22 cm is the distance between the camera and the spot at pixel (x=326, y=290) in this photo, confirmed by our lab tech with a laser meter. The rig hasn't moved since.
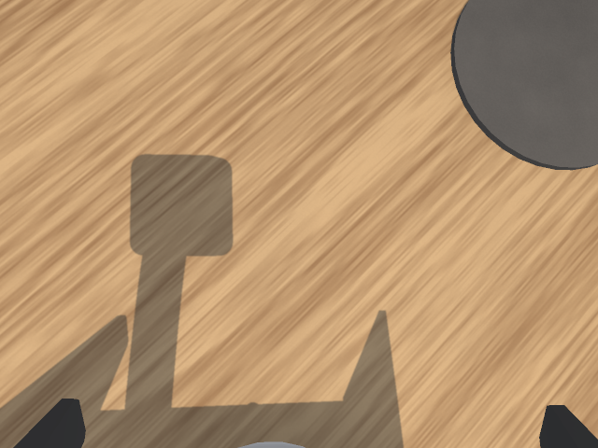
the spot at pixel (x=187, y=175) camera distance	22.1 cm
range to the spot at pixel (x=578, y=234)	24.1 cm
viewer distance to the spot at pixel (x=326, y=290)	22 cm
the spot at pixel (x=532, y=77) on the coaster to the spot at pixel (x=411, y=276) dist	10.9 cm
